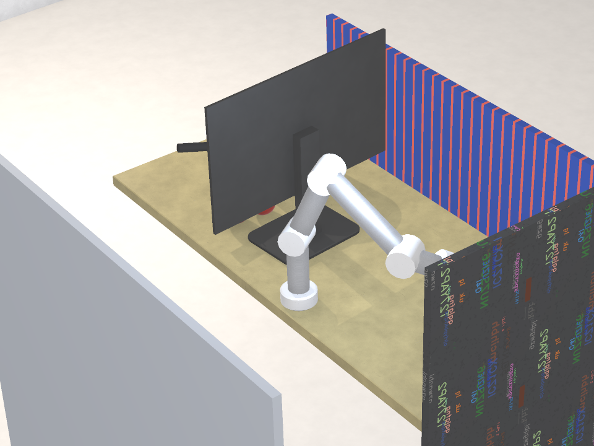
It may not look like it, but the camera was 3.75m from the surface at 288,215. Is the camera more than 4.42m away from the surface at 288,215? No
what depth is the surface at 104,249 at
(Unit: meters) 3.19m
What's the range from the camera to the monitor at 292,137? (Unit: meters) 3.53m
